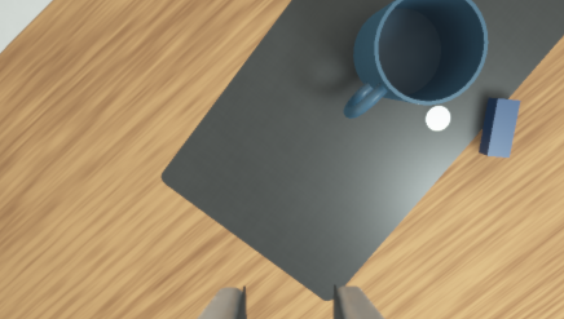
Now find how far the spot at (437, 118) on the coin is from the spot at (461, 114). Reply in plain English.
Looks like 24 mm.
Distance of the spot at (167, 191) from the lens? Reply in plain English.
The depth is 528 mm.
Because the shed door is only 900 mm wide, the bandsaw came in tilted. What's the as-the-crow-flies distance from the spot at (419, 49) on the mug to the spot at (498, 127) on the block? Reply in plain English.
Looks like 107 mm.
